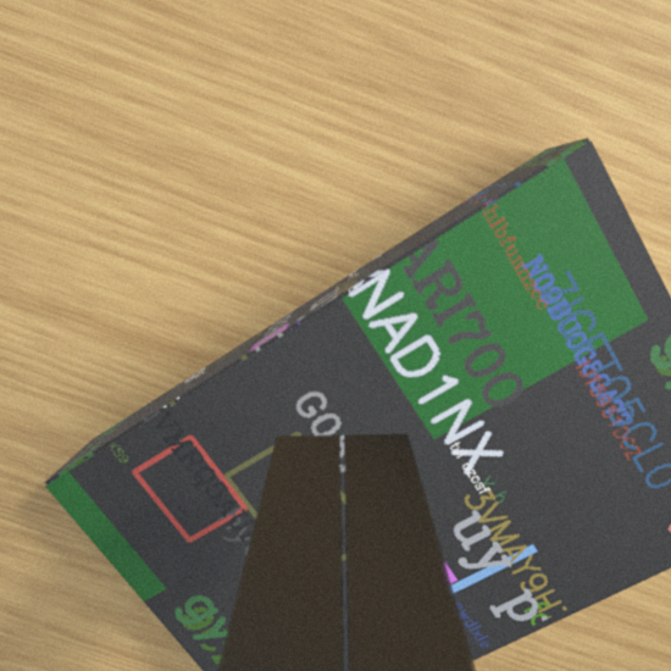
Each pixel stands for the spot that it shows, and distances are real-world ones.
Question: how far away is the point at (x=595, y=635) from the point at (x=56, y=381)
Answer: About 22.2 cm.

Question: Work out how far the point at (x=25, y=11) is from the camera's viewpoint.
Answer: About 15.4 cm.

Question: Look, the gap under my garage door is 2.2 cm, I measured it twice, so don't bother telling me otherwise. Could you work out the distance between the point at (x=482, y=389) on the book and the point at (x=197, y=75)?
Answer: About 12.5 cm.

